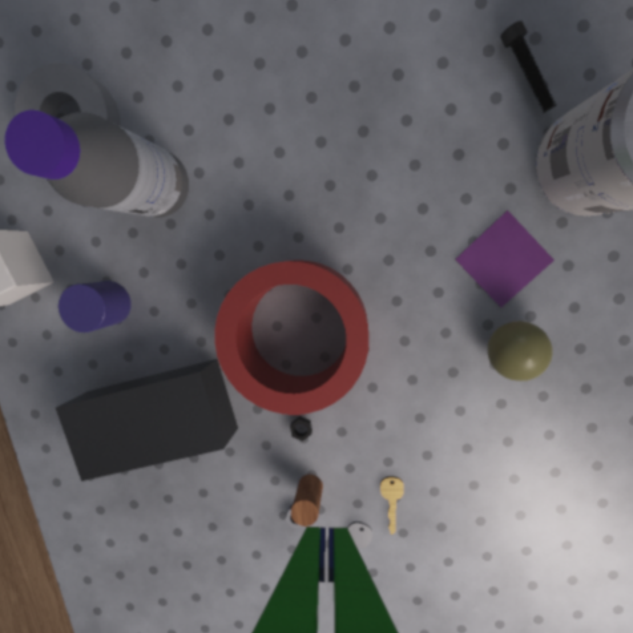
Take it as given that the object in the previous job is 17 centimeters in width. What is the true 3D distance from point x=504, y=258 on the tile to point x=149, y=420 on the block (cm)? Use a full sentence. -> The vector from point x=504, y=258 on the tile to point x=149, y=420 on the block has a length of 28.6 centimeters.
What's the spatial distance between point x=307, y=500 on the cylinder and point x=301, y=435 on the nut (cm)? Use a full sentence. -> In the real scene, point x=307, y=500 on the cylinder and point x=301, y=435 on the nut are separated by 5.1 centimeters, point to point.
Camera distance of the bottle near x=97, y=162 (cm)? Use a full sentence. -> Relative to the camera, the bottle near x=97, y=162 sits at a depth of 25.3 centimeters.
